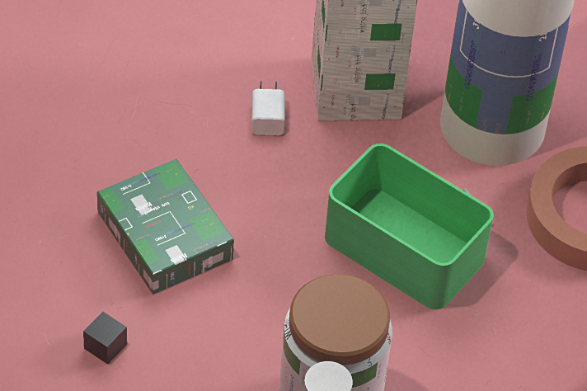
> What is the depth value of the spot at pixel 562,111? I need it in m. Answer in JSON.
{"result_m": 1.81}
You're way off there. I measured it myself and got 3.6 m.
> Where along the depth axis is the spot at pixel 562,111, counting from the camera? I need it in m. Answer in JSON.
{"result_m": 3.6}
